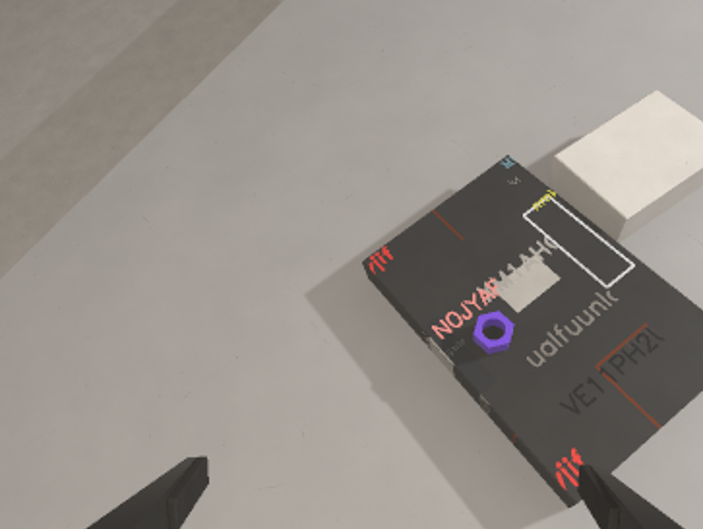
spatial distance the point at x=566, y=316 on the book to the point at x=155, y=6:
2.1 m
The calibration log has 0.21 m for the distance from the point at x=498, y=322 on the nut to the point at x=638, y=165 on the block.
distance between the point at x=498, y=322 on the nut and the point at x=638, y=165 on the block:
0.21 m
